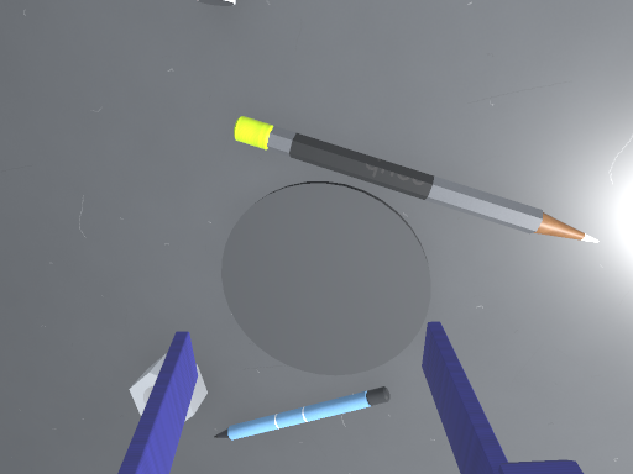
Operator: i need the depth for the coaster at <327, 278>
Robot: Estimated at 18.4 centimetres.
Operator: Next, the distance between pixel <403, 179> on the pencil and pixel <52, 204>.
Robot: Looks like 17.2 centimetres.
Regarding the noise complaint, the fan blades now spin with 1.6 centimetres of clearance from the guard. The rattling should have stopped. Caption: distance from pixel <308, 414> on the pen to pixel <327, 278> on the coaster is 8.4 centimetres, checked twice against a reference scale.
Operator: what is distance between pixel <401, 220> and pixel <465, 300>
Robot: Straight line: 5.2 centimetres.
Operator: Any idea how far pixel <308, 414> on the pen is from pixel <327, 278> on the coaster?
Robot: That's given as 8.4 centimetres.
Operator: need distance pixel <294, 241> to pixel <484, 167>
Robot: 9.1 centimetres
